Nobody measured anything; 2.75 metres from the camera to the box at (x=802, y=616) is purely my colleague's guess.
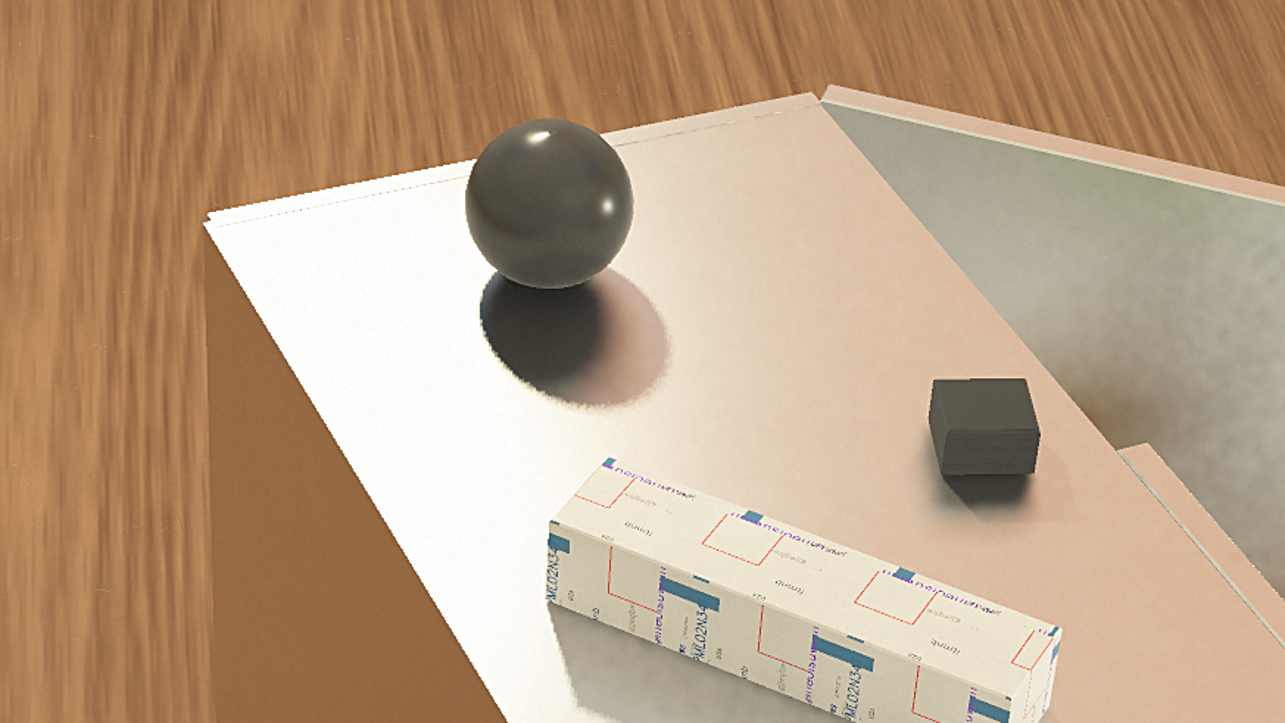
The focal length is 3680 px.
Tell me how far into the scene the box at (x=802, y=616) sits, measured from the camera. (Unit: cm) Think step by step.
Real size ≈ 18.5 cm
Opposite edges: (553, 515), (1045, 709)
Size in pixels = √((1045 − 553)² + (709 − 515)²) = 529 px
Depth = focal length × real size ÷ size in pixels = 3680 × 18.5 ÷ 529 = 128.7 cm
